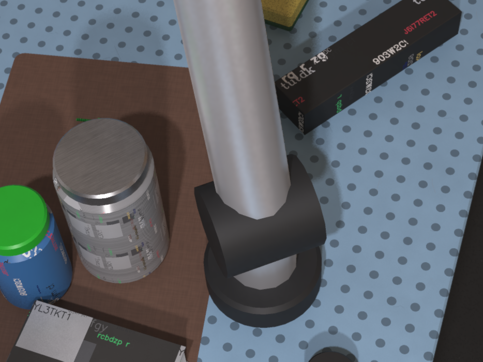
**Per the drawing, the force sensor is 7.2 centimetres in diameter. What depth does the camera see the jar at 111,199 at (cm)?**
90.6

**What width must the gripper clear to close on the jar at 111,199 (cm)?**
8.1

